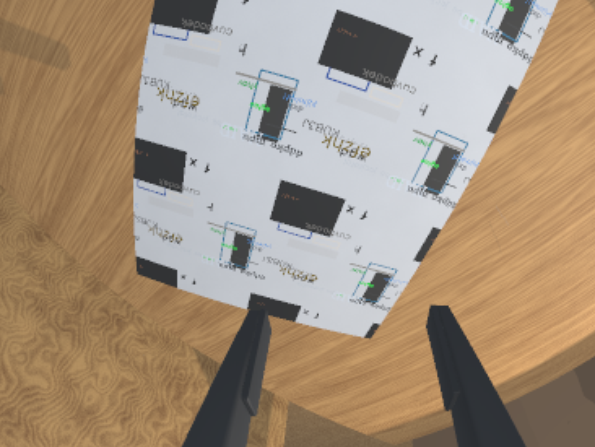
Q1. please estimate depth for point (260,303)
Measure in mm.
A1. 270 millimeters.

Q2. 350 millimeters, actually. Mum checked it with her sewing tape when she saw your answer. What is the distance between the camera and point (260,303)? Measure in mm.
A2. 350 millimeters.

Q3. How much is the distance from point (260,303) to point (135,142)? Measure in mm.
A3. 200 millimeters.

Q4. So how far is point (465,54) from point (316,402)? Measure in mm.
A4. 487 millimeters.

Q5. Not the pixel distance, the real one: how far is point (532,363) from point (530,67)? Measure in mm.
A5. 418 millimeters.

